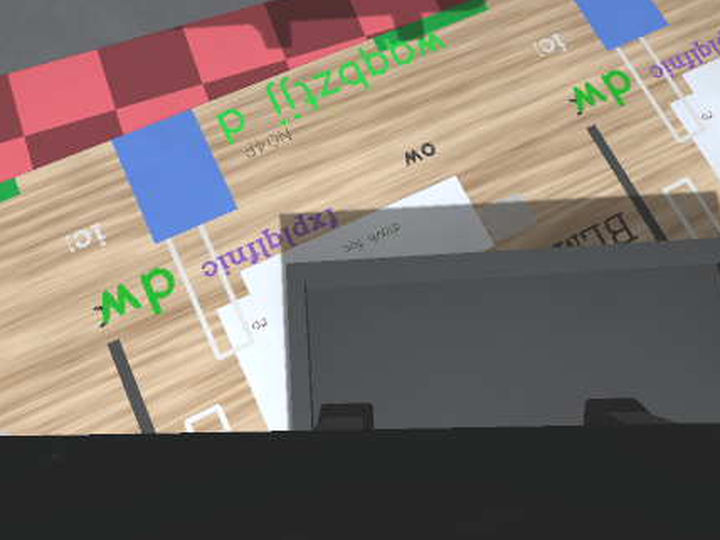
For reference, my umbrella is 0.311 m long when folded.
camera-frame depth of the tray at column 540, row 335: 0.243 m
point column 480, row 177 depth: 0.265 m
